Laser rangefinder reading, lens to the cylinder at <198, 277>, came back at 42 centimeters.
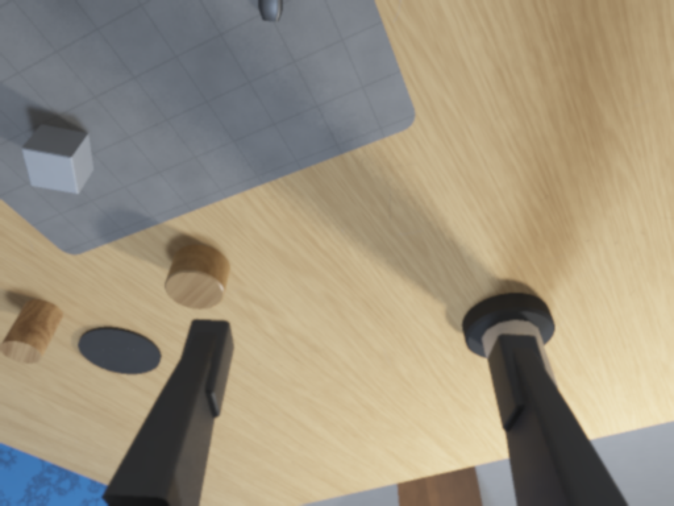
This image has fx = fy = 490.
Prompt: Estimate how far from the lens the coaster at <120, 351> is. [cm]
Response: 55.2 centimeters

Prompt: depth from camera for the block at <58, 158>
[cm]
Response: 33.7 centimeters

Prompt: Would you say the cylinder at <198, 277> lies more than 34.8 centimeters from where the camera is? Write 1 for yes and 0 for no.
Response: 1

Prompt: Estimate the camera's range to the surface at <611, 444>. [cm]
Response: 245.6 centimeters

